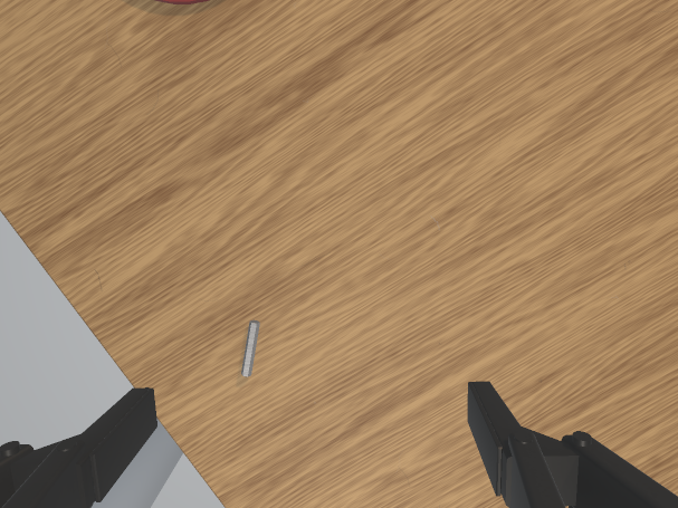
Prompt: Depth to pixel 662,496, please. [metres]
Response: 0.104 m from the camera.

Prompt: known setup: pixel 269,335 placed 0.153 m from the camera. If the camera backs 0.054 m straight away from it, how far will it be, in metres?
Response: That comes to 0.207 m.

